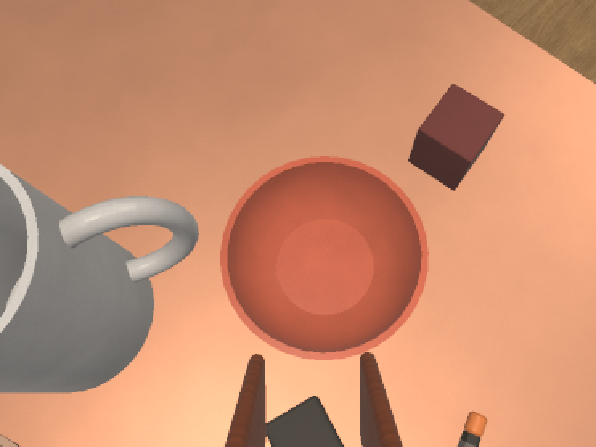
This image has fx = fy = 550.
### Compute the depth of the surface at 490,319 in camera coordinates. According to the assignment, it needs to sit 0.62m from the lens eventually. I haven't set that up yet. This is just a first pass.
about 0.254m

